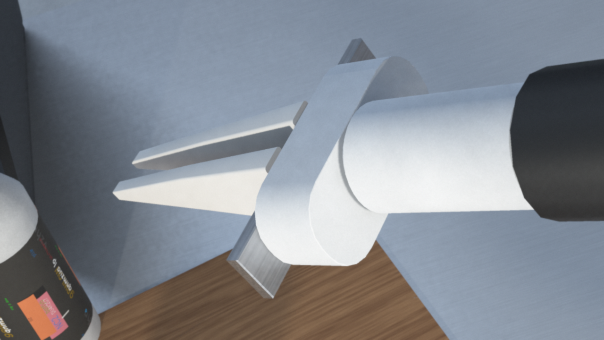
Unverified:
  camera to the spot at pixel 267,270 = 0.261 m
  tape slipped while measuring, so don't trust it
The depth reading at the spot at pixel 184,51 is 0.943 m.
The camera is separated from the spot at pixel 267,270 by 0.379 m.
